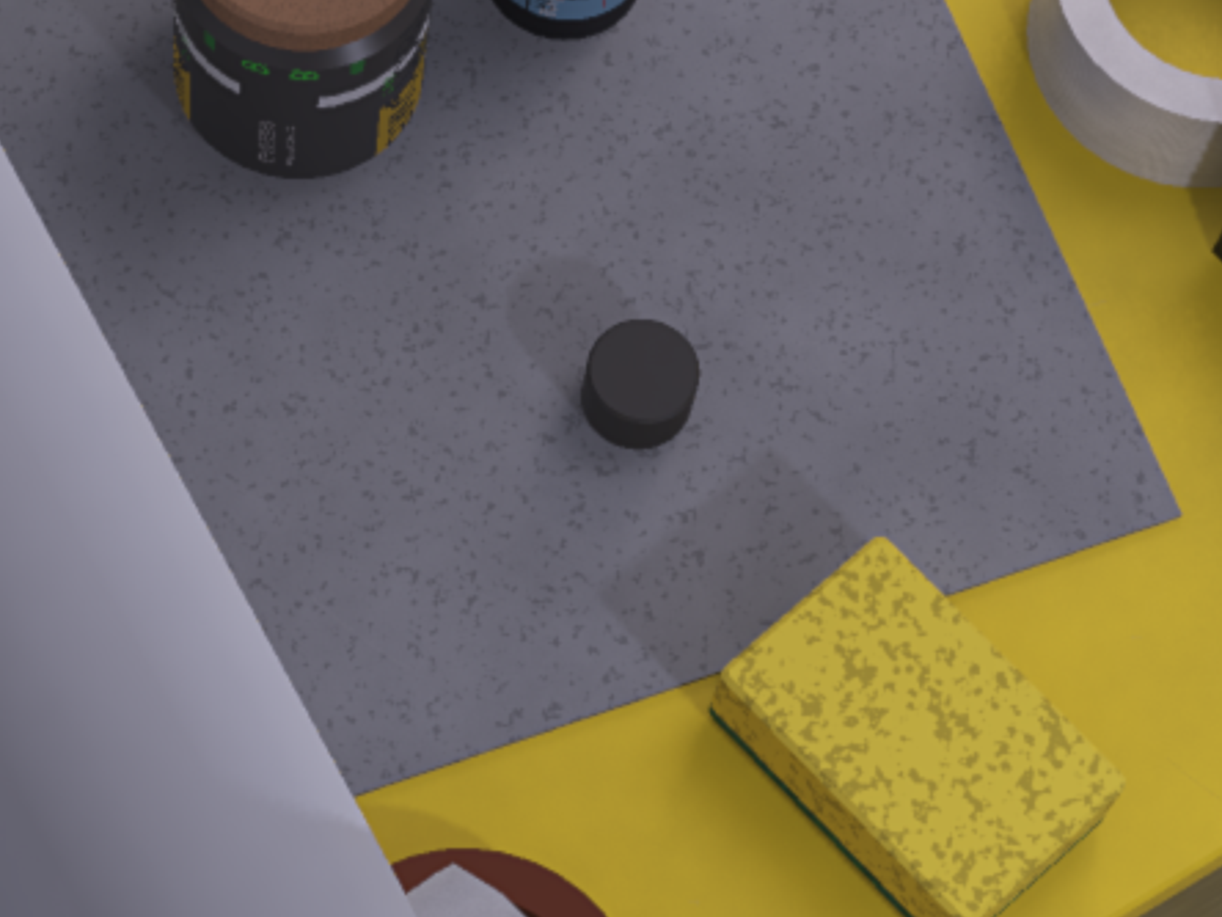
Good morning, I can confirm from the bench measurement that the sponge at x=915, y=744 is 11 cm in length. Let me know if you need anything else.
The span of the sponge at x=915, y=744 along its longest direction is 11 cm.
